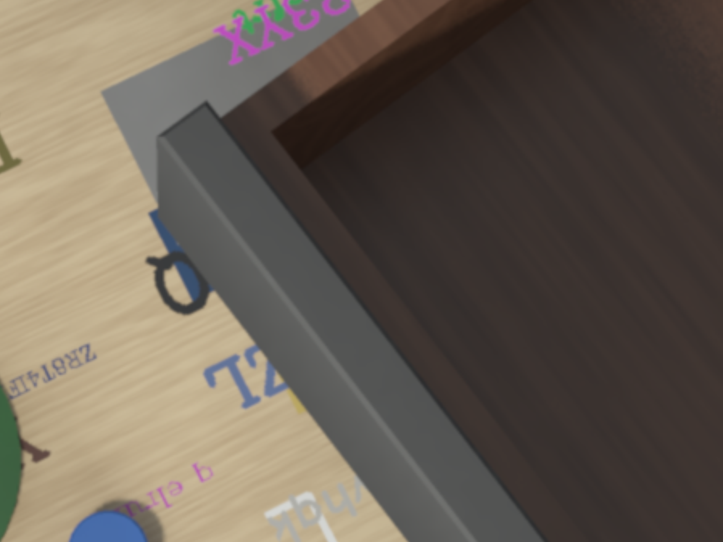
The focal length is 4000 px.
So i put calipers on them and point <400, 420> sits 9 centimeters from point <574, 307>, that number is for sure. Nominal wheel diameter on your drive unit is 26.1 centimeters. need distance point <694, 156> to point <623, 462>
Roughly 6.7 centimeters
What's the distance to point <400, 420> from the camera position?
Roughly 75.4 centimeters
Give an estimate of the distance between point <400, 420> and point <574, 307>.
9 centimeters
